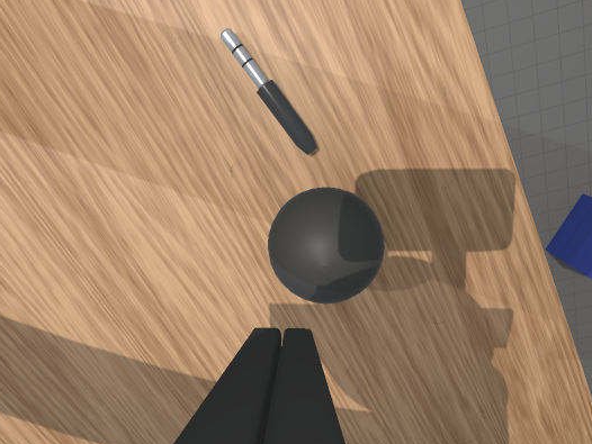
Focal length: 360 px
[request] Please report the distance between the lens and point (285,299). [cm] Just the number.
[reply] 21.8
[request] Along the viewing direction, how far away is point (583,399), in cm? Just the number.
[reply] 21.9
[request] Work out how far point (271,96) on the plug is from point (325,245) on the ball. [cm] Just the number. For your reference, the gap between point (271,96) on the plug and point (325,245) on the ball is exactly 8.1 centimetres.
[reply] 8.1
